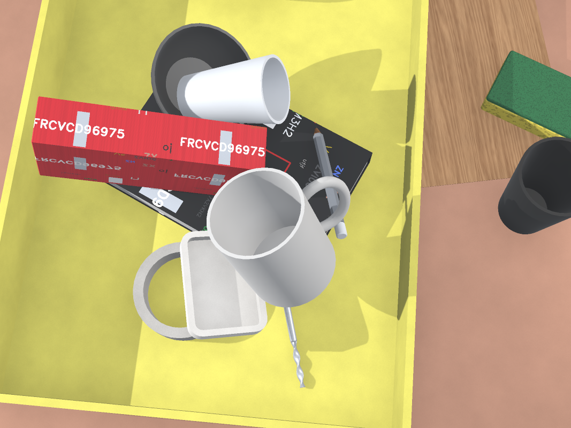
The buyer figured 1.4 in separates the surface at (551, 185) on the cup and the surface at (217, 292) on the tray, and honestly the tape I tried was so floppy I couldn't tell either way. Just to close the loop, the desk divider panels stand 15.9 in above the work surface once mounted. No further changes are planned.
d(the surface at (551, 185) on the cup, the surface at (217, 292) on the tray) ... 13.9 in.
